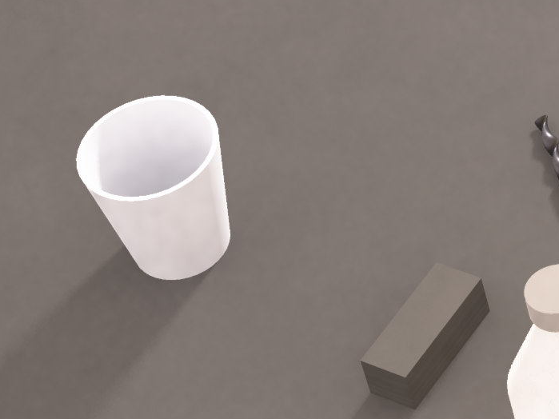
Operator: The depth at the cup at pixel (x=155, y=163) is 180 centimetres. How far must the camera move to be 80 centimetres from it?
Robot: 100 centimetres
